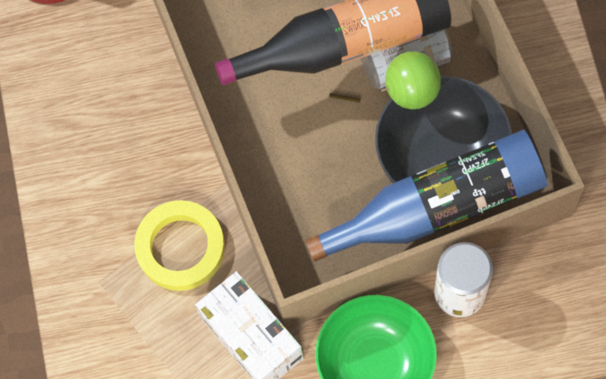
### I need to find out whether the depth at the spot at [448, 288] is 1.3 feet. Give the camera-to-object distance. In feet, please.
Maybe 5.9 feet.

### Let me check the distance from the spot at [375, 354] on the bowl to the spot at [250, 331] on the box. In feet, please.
0.6 feet or so.

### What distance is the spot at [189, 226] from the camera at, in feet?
It's 6.5 feet away.

